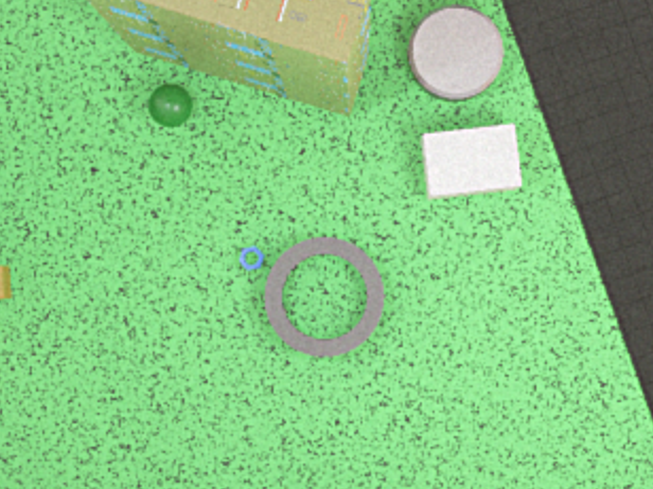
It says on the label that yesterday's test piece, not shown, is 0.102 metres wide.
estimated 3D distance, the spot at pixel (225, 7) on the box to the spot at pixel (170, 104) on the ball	0.292 metres.
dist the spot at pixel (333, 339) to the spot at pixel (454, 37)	0.289 metres.
